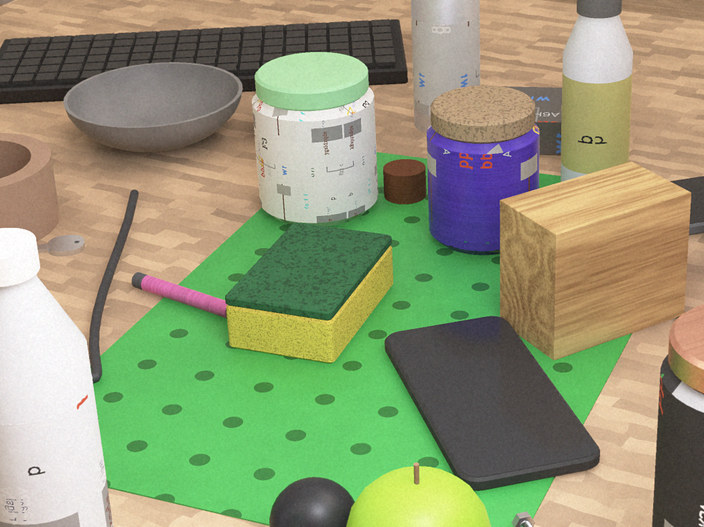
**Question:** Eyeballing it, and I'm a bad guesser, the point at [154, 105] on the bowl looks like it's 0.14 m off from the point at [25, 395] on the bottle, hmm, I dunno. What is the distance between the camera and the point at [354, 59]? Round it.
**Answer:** 1.07 m

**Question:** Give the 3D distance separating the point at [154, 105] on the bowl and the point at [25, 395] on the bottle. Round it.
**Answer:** 0.63 m

